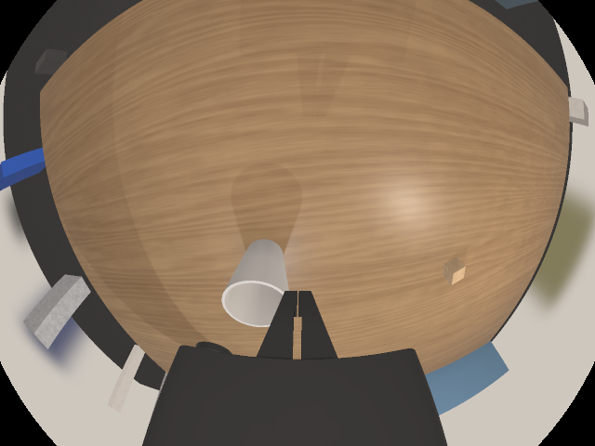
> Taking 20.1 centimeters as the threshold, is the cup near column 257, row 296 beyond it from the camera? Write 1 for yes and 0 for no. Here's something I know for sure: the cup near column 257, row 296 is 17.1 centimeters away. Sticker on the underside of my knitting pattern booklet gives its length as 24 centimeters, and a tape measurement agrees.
0
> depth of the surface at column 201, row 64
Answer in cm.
12.1
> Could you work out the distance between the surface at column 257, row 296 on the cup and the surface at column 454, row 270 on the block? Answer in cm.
23.6
